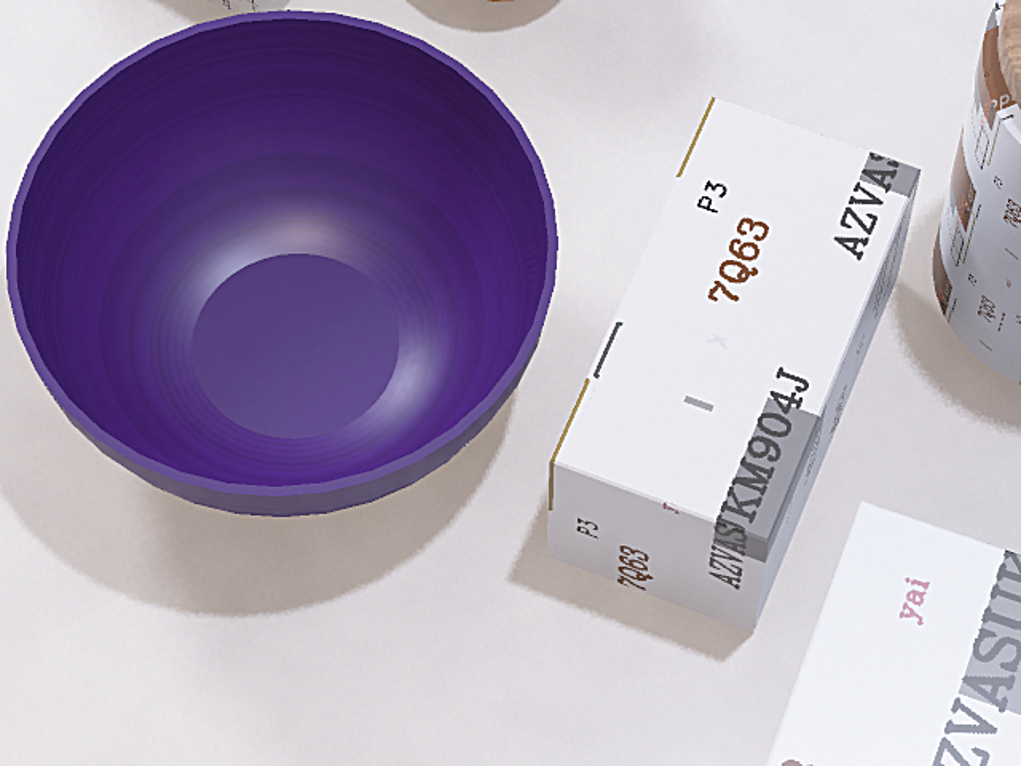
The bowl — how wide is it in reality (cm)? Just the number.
16.2

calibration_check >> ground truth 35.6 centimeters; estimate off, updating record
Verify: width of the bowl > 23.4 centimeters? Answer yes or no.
yes

